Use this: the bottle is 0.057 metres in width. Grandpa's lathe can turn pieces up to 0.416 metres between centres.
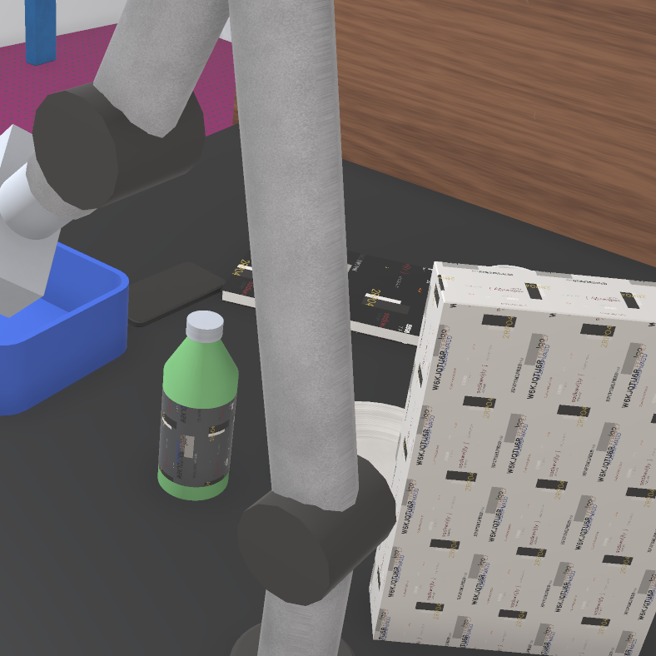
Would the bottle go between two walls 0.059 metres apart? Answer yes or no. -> yes
